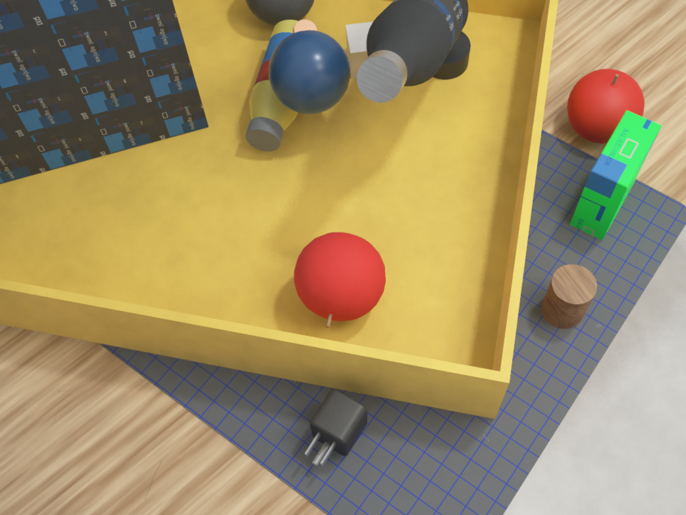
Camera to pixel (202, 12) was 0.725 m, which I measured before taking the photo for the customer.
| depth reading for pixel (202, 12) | 0.725 m. |
